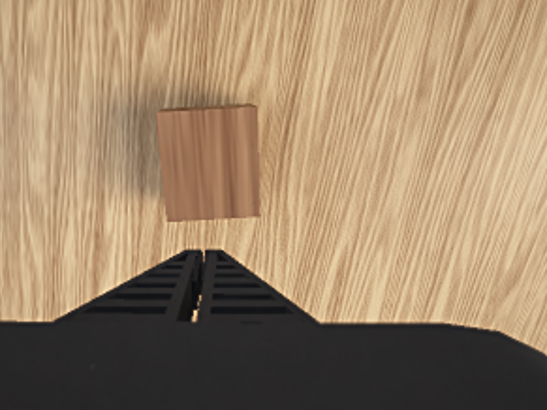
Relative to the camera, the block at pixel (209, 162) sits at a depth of 17.8 centimeters.
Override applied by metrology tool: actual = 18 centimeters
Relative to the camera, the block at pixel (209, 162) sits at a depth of 18 centimeters.
